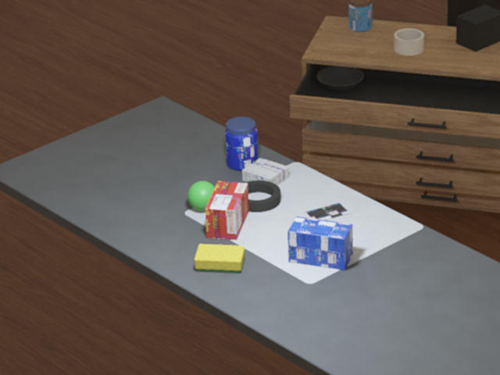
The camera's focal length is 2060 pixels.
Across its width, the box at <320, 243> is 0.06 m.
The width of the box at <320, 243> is 0.06 m.
